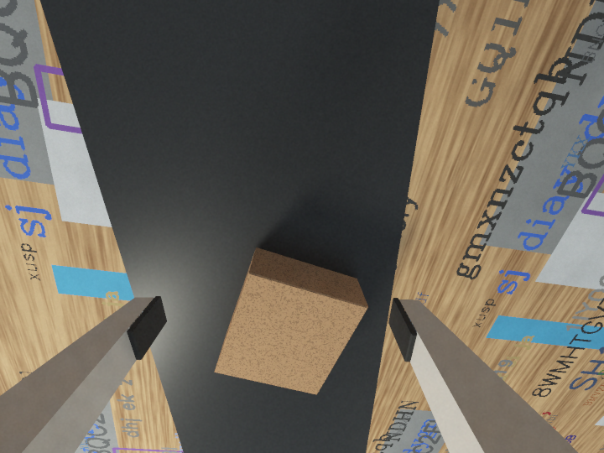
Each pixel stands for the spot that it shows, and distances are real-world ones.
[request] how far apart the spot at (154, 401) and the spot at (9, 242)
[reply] around 187 mm
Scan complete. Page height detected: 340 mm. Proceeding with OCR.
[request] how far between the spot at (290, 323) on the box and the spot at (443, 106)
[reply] around 169 mm
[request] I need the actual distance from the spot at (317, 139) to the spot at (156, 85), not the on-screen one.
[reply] around 98 mm
